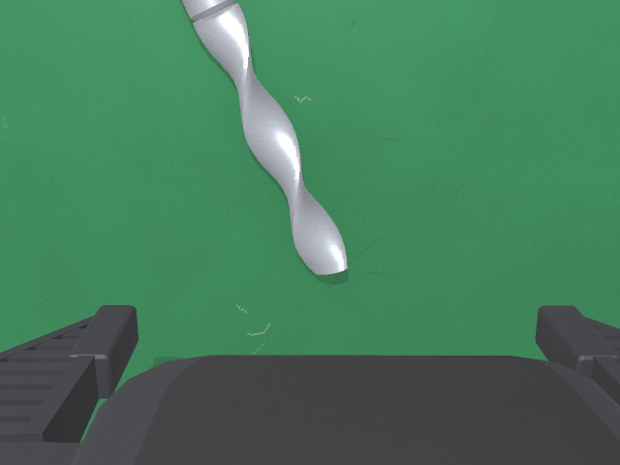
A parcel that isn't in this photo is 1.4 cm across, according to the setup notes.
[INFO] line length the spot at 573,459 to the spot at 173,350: 13.7 cm.
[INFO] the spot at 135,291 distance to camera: 18.2 cm.
